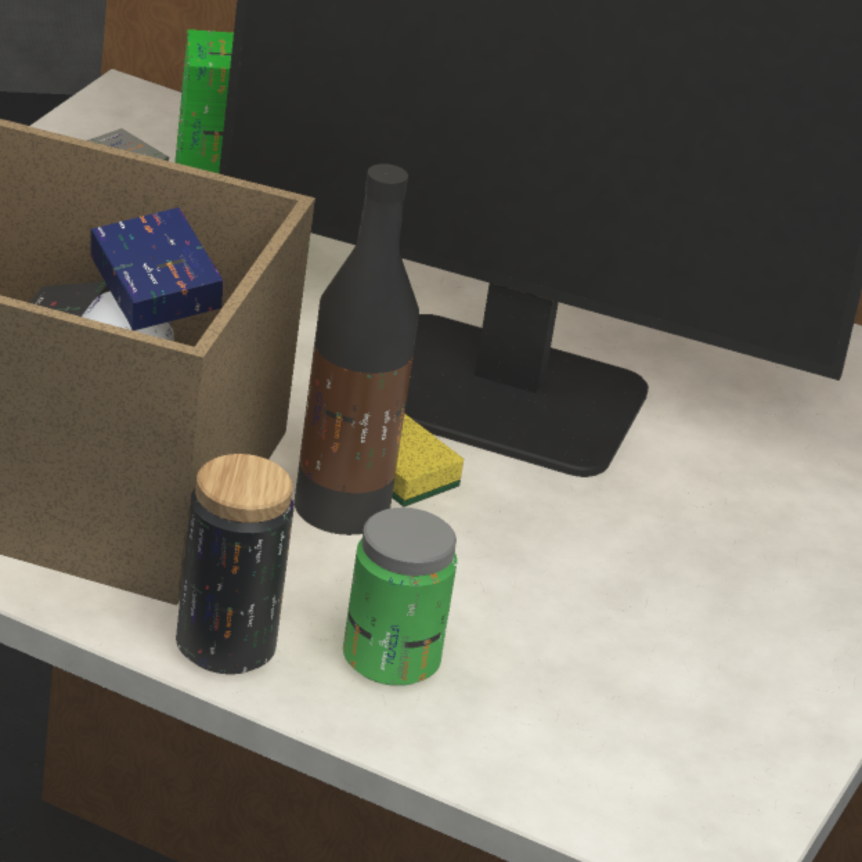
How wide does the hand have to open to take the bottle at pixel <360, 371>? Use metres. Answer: 0.07 metres
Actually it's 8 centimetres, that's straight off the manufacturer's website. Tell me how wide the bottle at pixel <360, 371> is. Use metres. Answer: 0.08 metres
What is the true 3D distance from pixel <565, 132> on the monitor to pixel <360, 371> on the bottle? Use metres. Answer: 0.3 metres
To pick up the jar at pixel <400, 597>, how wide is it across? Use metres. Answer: 0.08 metres
